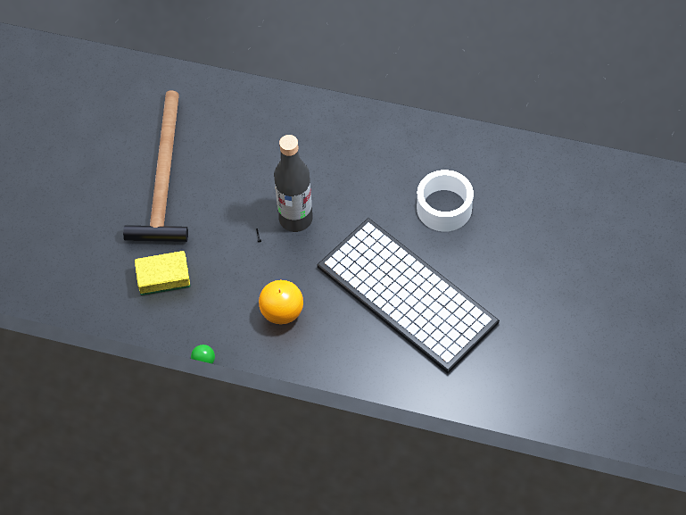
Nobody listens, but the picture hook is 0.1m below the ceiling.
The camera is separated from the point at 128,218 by 2.73m.
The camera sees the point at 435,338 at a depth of 2.58m.
